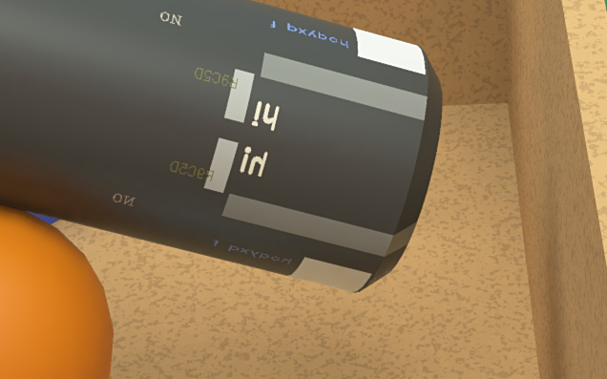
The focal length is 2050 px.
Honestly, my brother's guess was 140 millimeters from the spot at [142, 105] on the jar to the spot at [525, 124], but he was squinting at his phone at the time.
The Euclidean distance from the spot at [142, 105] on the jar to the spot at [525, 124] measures 171 millimeters.
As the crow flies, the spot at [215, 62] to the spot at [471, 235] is 195 millimeters.
